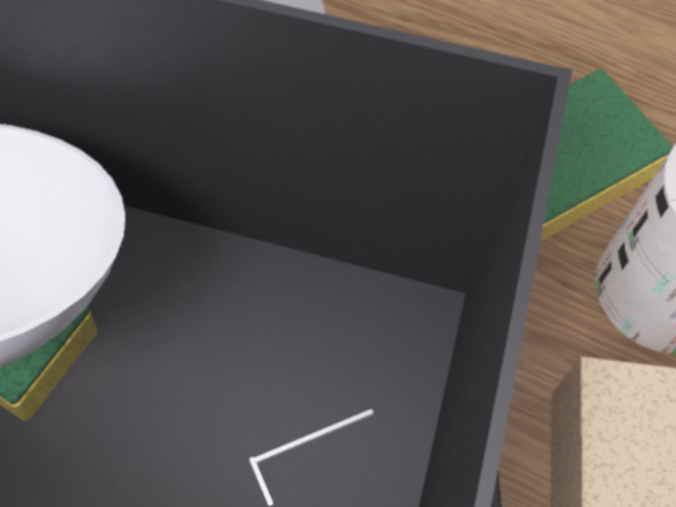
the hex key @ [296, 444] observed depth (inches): 22
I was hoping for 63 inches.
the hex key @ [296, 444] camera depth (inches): 22
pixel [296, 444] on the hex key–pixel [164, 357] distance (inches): 4
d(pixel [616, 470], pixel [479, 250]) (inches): 5
